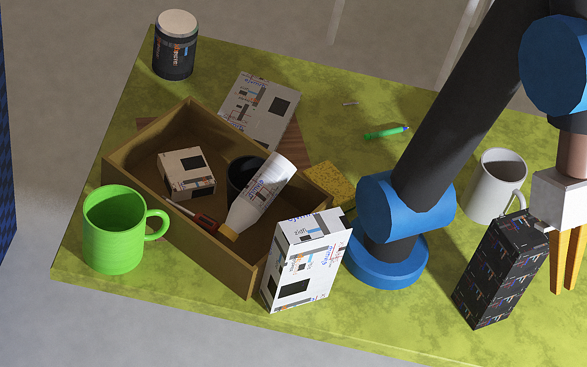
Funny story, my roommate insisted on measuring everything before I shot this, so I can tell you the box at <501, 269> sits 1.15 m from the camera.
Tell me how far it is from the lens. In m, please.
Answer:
1.15
